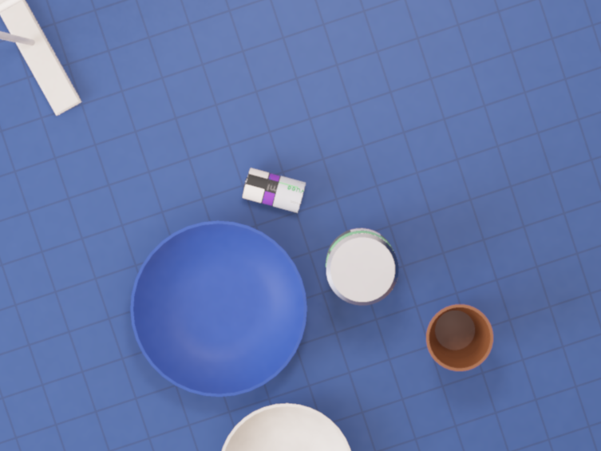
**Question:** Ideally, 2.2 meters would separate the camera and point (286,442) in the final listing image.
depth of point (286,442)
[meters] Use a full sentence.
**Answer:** The camera depth at point (286,442) is 2.41 meters.

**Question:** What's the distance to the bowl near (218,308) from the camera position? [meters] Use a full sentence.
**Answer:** The camera depth at the bowl near (218,308) is 2.41 meters.

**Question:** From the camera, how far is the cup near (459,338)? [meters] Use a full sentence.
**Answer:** In camera coordinates, the cup near (459,338) has a depth of 2.4 meters.

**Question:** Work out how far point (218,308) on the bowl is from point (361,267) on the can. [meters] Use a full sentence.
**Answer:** In the real scene, point (218,308) on the bowl and point (361,267) on the can are separated by 0.19 meters, point to point.

